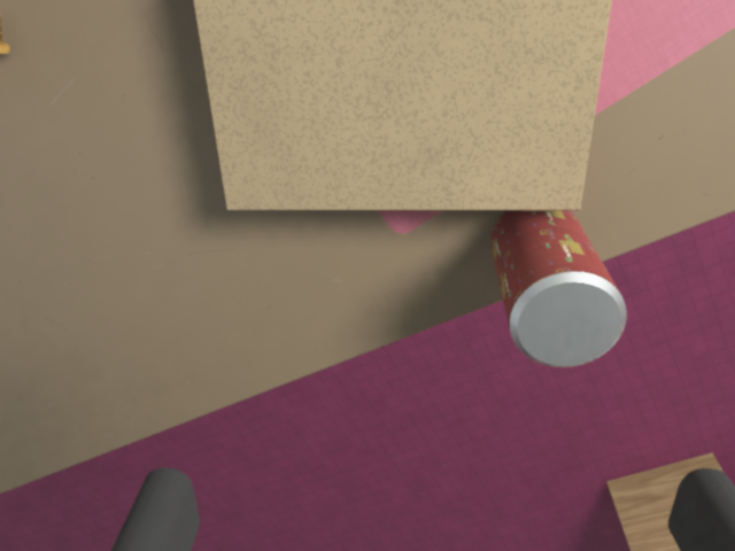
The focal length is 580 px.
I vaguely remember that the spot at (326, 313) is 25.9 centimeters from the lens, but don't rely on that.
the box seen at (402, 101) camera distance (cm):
35
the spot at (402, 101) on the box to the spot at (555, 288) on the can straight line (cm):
14.2
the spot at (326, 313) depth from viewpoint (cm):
49.3
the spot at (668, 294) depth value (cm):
129.6
